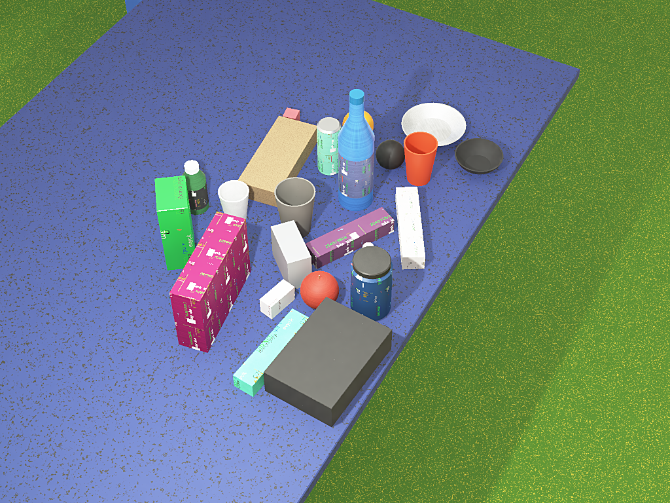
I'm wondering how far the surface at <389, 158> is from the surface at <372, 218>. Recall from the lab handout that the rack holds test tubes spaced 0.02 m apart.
Approx. 0.18 m.
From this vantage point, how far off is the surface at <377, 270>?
Approx. 2.16 m.
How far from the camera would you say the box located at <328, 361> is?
Approx. 2.12 m.
